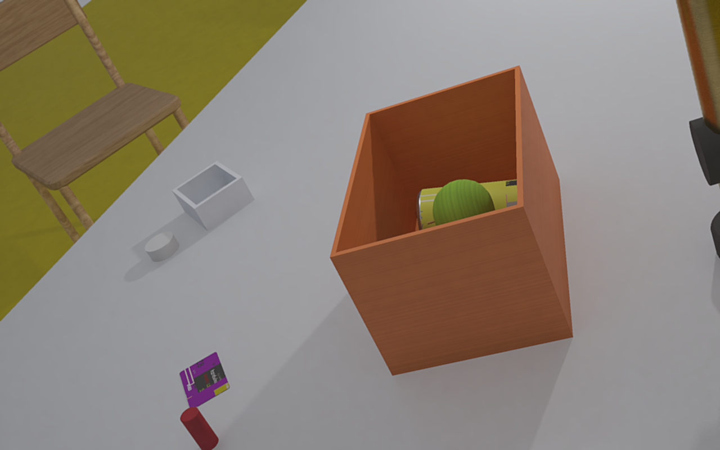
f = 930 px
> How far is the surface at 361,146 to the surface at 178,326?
0.383 metres.
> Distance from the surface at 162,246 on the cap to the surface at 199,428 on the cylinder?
0.483 metres.
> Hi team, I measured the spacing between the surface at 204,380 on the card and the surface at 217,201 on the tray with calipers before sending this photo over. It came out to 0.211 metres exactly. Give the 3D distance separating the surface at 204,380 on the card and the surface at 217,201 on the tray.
0.211 metres.
